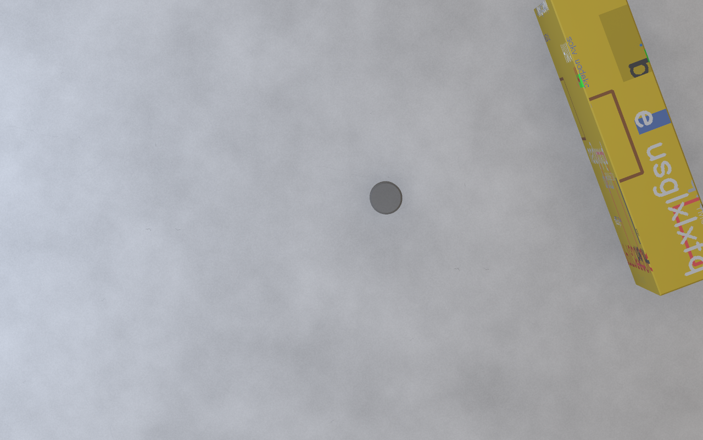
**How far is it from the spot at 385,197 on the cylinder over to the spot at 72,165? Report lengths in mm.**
190 mm

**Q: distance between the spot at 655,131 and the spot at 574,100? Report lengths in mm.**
74 mm

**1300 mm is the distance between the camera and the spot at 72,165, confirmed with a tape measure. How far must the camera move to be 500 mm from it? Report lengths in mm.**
800 mm

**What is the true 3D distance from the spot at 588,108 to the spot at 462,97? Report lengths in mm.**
119 mm

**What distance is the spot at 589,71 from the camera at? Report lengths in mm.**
1191 mm

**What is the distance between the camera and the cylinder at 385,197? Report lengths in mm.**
1272 mm

